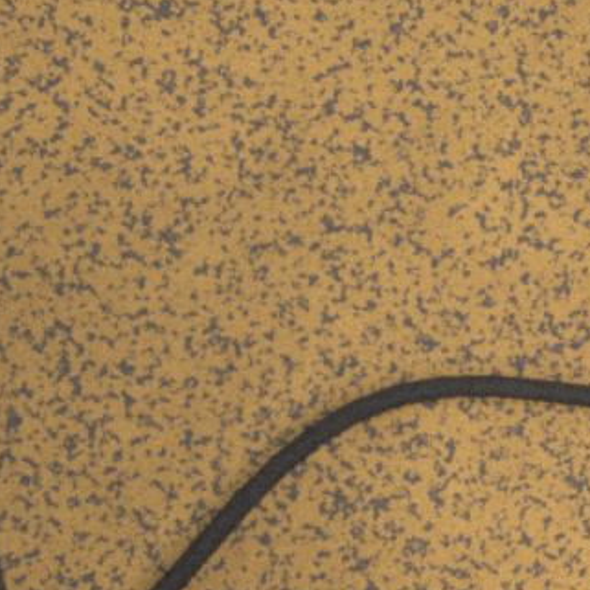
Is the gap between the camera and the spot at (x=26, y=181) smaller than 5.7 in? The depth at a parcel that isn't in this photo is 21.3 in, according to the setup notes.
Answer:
nope
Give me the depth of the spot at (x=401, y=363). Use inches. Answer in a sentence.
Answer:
The depth at the spot at (x=401, y=363) is 7.2 in.
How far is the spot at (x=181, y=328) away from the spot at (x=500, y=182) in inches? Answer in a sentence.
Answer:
The Euclidean distance from the spot at (x=181, y=328) to the spot at (x=500, y=182) measures 3 in.
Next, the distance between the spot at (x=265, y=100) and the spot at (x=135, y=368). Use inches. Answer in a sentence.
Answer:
Measured point to point, the spot at (x=265, y=100) and the spot at (x=135, y=368) are 2.5 in apart.
